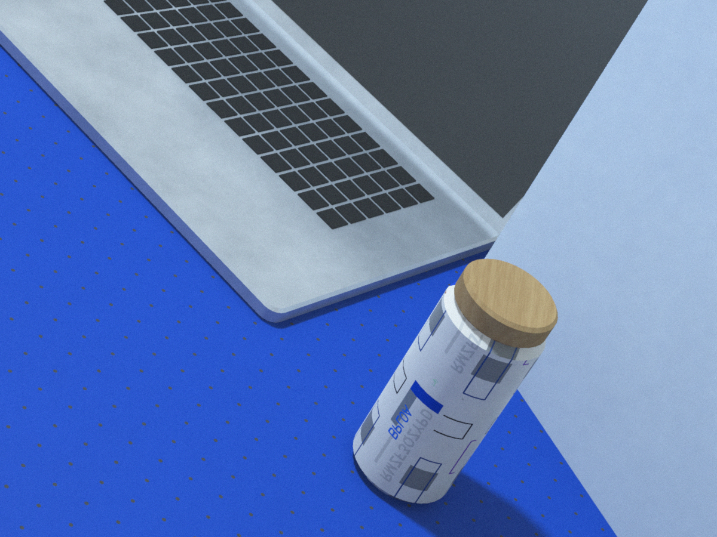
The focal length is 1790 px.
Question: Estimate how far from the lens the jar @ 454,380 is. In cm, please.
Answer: Close to 94.4 centimetres.

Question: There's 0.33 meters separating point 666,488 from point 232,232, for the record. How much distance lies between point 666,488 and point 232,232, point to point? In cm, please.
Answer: It's 33 centimetres.

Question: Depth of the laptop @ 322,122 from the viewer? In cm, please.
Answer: The camera is 135.3 centimetres from the laptop @ 322,122.

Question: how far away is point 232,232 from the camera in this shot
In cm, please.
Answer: Depth: 119.6 centimetres.

